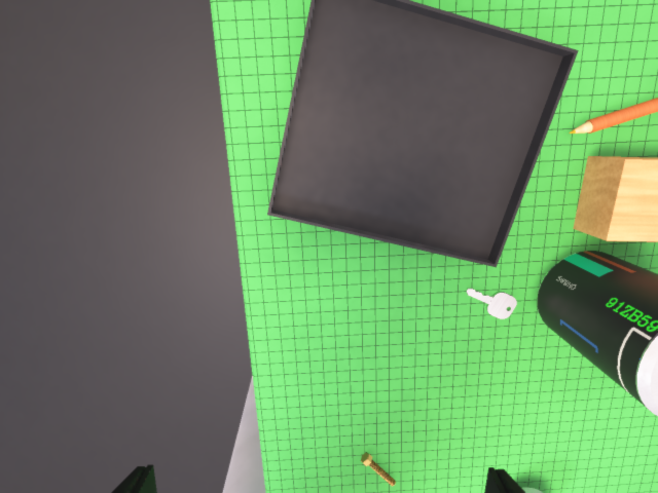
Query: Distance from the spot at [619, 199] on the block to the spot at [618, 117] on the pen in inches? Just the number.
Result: 2.4
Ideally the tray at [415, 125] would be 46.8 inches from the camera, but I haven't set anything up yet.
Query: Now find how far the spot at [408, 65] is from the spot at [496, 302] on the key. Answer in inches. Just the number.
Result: 7.6
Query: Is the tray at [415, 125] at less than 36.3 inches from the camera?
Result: Yep
